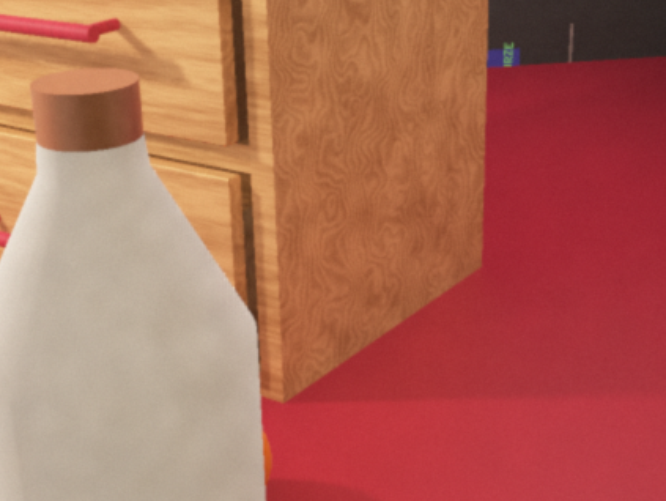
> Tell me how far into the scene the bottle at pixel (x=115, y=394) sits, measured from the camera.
32.1 centimeters
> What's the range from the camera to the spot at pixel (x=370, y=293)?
86.5 centimeters
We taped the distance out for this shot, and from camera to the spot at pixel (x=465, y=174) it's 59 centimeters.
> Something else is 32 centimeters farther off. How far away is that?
91 centimeters
